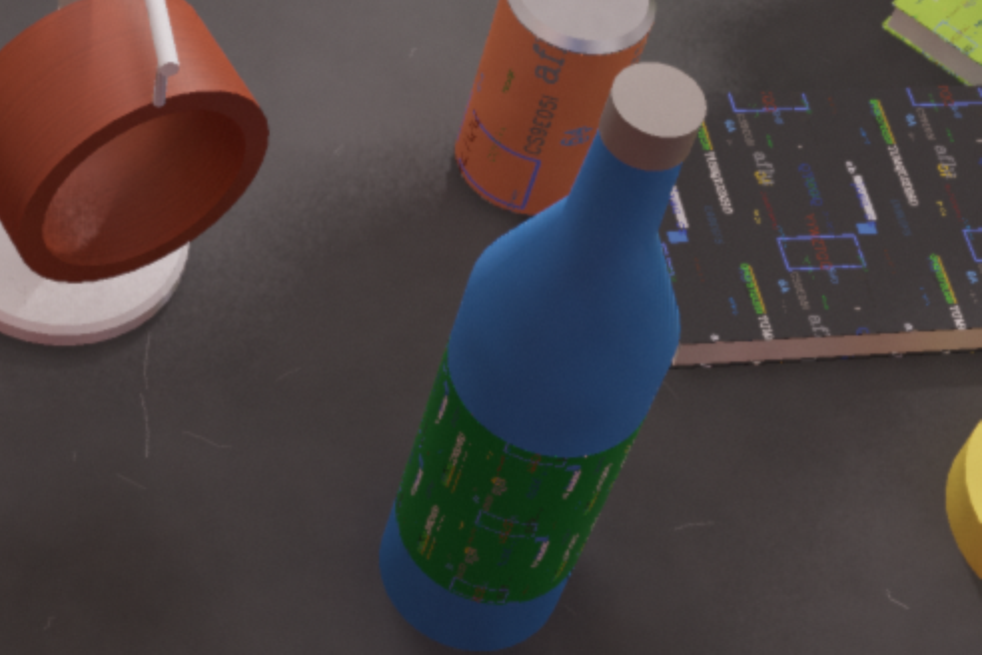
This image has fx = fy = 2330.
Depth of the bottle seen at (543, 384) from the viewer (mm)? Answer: Somewhere near 786 millimeters.
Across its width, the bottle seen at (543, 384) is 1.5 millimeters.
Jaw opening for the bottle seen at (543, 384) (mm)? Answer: 1.5 millimeters can't be right. It looks like about 73 millimeters.
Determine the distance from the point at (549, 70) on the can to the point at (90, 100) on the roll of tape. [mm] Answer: 303 millimeters or so.
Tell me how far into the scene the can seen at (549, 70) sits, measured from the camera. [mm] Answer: About 992 millimeters.
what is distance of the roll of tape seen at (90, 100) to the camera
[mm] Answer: It's roughly 742 millimeters from the lens.
